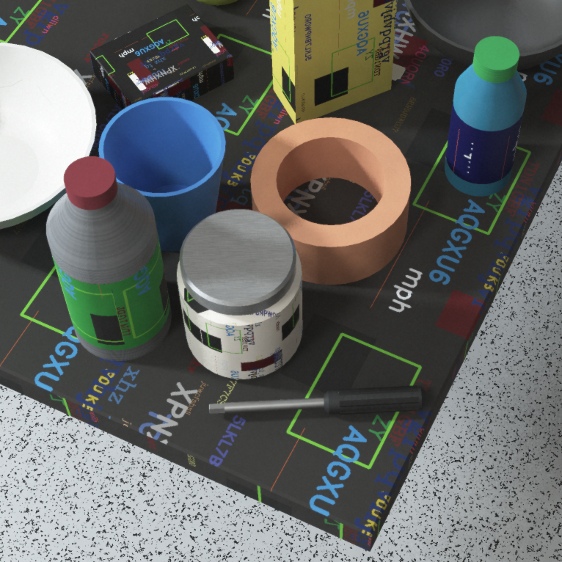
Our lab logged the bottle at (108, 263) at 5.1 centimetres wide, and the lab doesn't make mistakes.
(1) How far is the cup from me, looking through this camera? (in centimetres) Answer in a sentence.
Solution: The range from the camera to the cup is 77.4 centimetres.
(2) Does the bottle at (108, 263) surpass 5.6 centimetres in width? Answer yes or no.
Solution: no
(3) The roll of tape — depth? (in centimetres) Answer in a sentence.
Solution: The depth at the roll of tape is 78.3 centimetres.
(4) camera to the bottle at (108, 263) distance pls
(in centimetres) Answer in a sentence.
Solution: The camera is separated from the bottle at (108, 263) by 65.2 centimetres.
